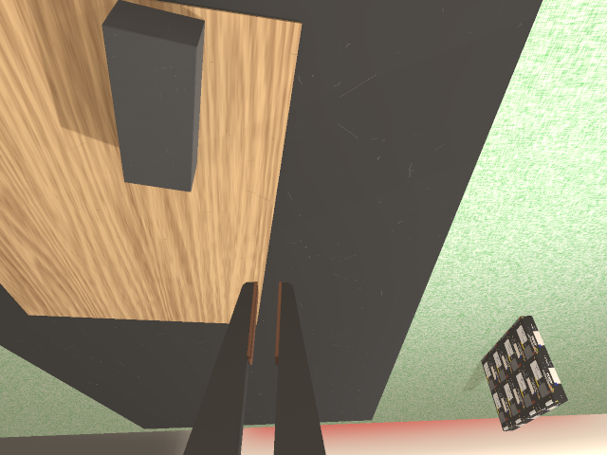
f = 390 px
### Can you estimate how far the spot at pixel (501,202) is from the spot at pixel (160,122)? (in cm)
About 144.8 cm.

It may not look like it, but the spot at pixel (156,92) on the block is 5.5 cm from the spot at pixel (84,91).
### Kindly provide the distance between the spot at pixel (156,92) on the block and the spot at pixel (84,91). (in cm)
5.5 cm.

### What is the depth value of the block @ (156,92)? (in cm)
About 17.6 cm.

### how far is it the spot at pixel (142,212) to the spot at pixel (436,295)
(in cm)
About 182.6 cm.

